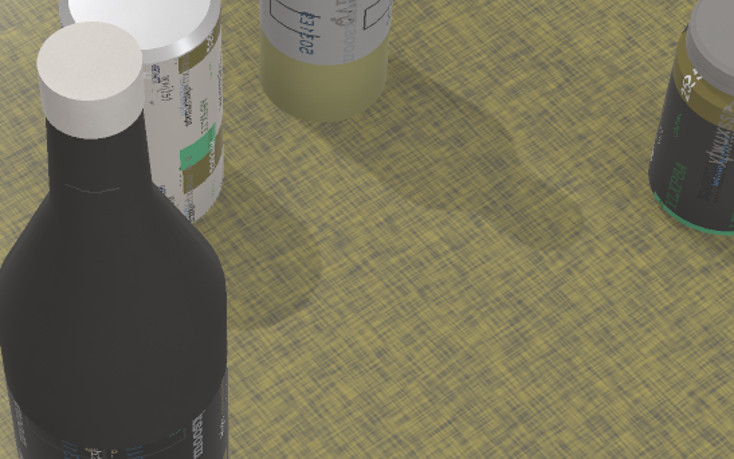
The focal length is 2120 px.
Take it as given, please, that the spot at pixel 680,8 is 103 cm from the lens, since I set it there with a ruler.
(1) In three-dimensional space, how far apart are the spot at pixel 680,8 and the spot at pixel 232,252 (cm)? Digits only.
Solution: 26
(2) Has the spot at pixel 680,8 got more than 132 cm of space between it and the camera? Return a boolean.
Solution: false
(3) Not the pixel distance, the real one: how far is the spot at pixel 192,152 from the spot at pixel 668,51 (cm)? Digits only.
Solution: 25
